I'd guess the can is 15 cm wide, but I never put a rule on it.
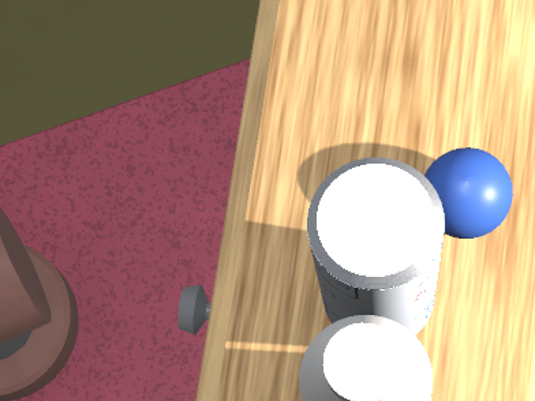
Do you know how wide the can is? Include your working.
Depth: about 51.7 cm
Edge pixels: (308, 233), (440, 252)
Apparent size = sqrt((440 - 308)^2 + (252 - 233)^2) = 133 px
Focal length: about 1350 px
Real size = depth * apparent size / focal length = 51.7 * 133 / 1350 = 5.1 cm
